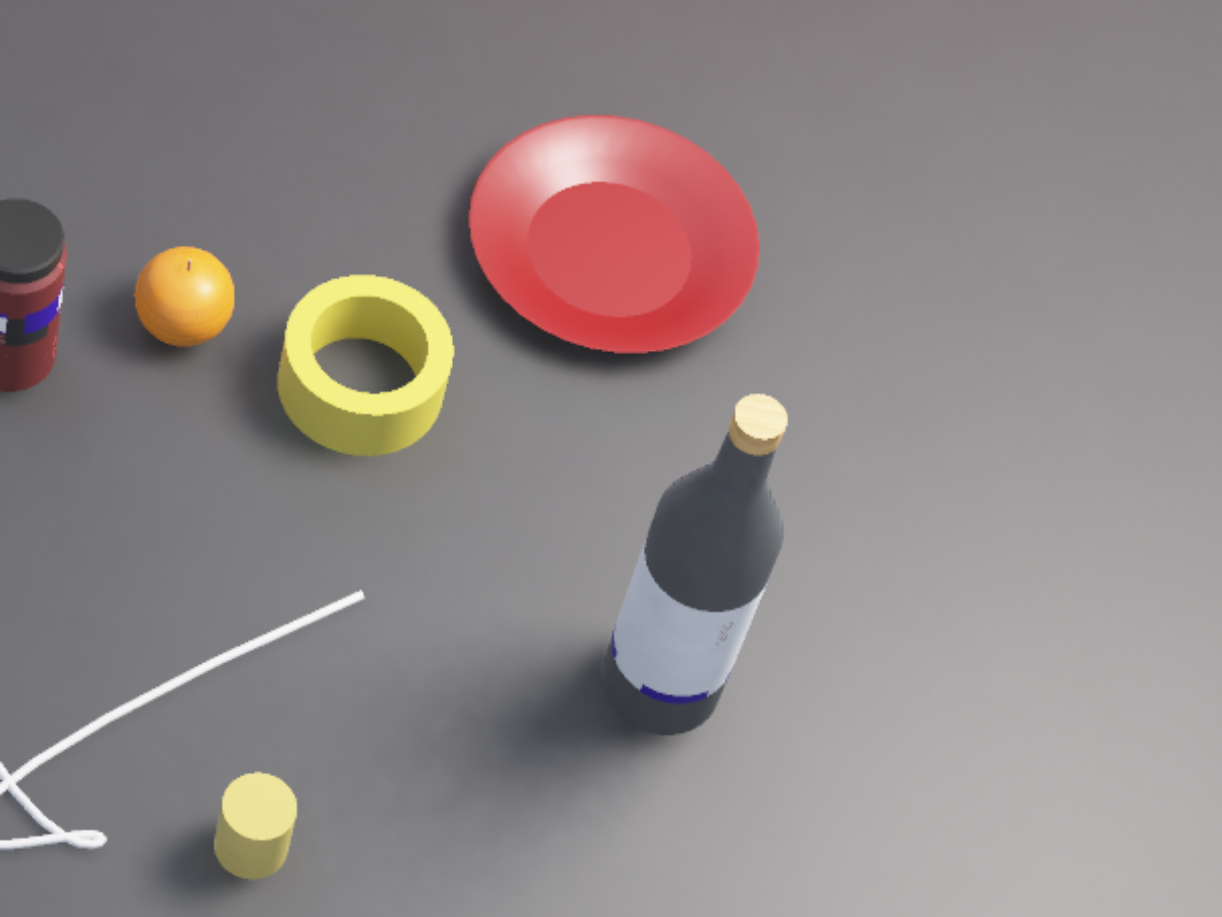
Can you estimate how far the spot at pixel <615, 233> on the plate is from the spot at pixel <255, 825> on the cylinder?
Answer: Roughly 1.8 ft.
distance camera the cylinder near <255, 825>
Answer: Roughly 7.6 ft.
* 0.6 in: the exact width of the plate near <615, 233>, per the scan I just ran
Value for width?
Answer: Roughly 0.6 ft. The 0.6 in figure must have the wrong number or unit.
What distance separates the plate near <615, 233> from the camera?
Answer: Roughly 8.7 ft.
